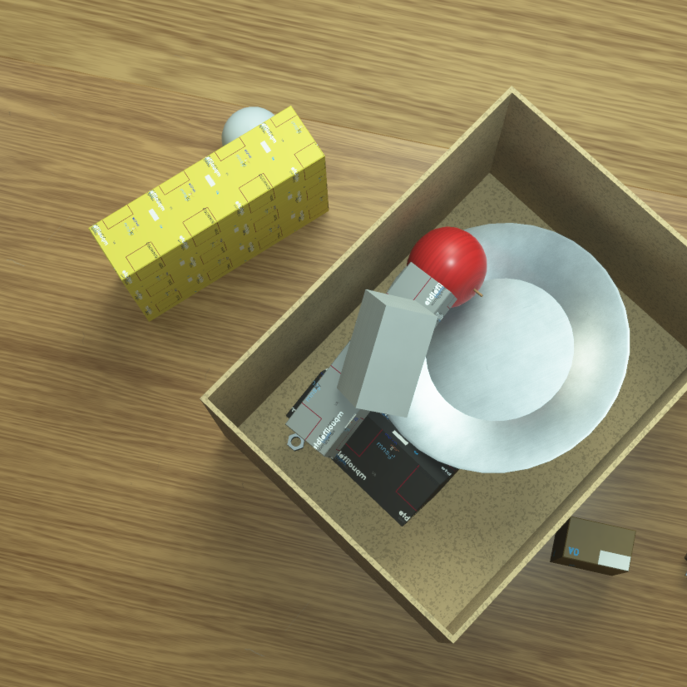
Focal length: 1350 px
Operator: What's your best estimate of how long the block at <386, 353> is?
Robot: 10.2 centimetres
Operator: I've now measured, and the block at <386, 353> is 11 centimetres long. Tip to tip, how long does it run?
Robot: 11 centimetres
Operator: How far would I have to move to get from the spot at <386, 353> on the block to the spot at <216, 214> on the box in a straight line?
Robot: 24.1 centimetres
